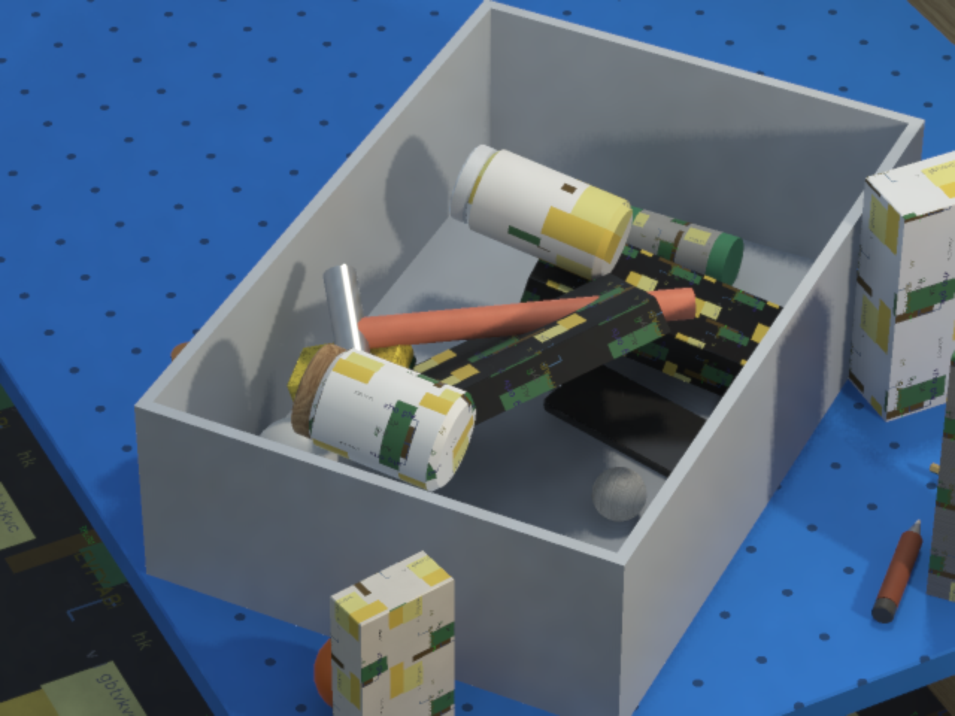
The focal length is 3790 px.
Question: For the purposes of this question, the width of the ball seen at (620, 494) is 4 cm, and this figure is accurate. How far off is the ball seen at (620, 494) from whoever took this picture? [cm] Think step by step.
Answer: True size = 4.0 cm (your figure)
Opposite edges: (593, 494), (645, 494)
Size in pixels = 645 - 593 = 52 px
Distance = focal length * true size / size in pixels = 3790 * 4.0 / 52 = 291.5 cm
